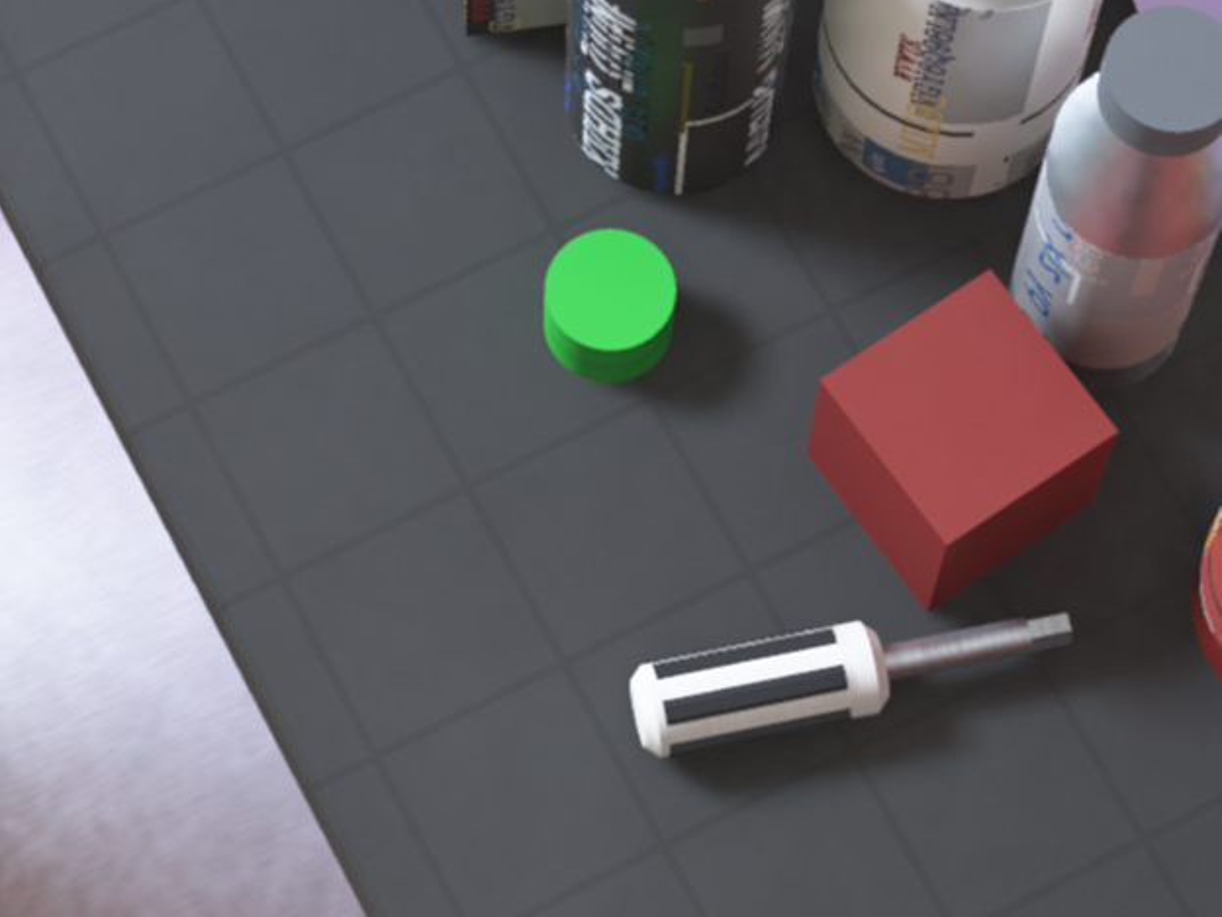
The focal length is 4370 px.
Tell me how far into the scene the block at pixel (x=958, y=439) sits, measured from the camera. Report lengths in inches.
39.3 inches

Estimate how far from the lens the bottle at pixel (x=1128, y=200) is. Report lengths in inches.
37.7 inches

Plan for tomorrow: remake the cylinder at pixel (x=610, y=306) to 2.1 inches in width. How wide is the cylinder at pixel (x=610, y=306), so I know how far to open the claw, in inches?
1.2 inches

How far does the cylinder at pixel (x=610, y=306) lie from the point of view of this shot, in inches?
41 inches

